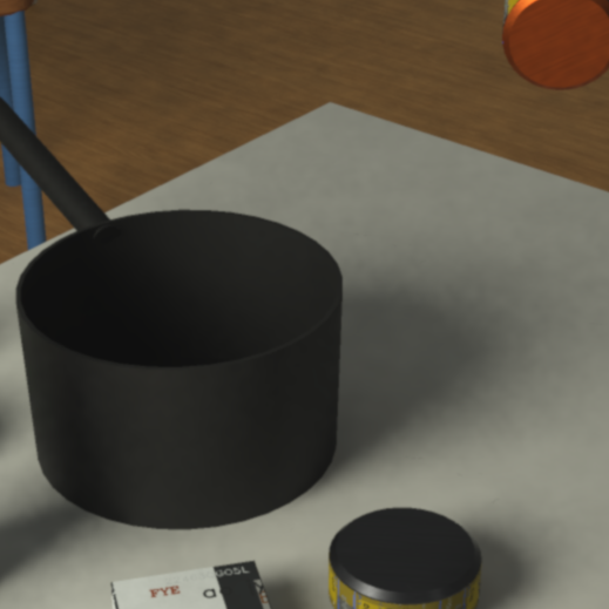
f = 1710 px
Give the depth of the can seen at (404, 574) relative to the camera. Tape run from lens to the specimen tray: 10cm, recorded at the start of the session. About 92cm
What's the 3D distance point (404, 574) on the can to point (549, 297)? About 39cm
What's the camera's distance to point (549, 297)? About 126cm
